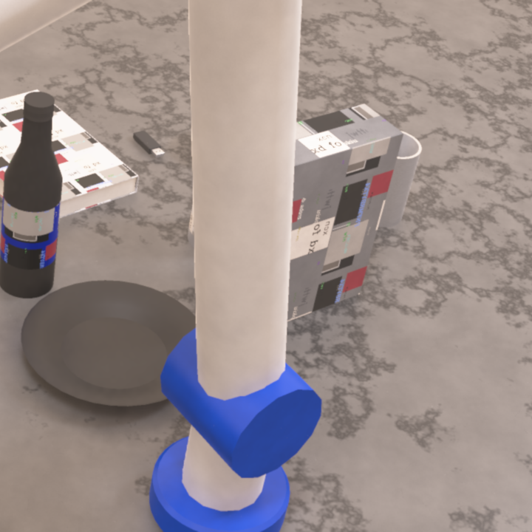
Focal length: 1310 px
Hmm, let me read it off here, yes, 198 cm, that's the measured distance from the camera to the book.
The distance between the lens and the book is 198 cm.
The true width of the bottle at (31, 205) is 7 cm.
